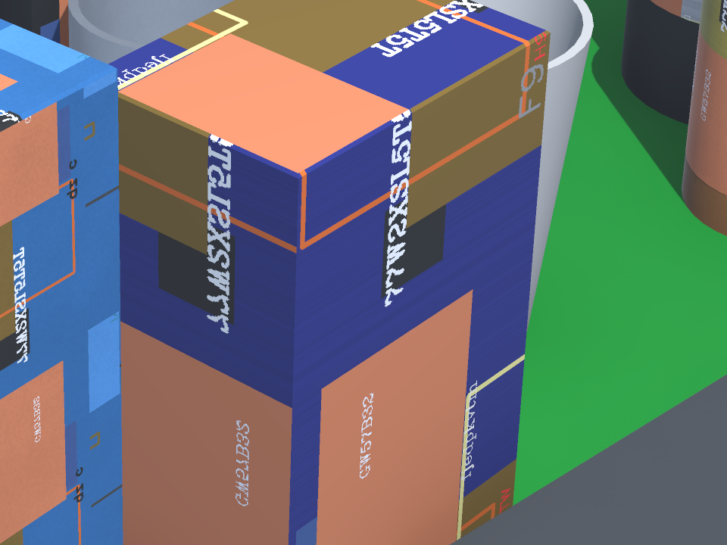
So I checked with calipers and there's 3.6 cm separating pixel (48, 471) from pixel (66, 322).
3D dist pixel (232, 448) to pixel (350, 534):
4.4 cm
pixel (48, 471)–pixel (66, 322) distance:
3.6 cm
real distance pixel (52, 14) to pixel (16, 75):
29.1 cm
